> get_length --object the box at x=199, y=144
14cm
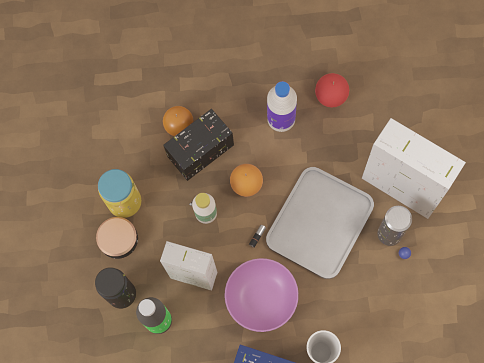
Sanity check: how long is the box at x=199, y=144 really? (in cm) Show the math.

Physical size ≈ 14.0 cm (as stated)
So the length is 14.0 cm.
